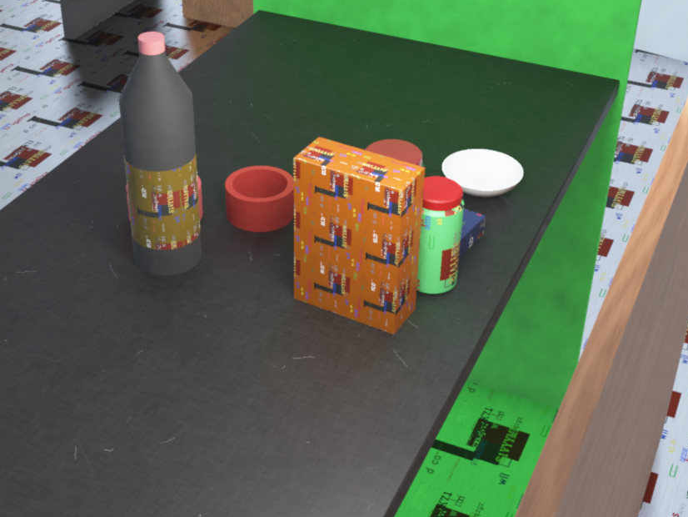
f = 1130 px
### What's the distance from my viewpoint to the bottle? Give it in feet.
approximately 4.5ft

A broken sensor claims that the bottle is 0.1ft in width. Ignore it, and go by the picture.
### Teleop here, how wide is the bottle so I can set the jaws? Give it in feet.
approximately 0.3ft

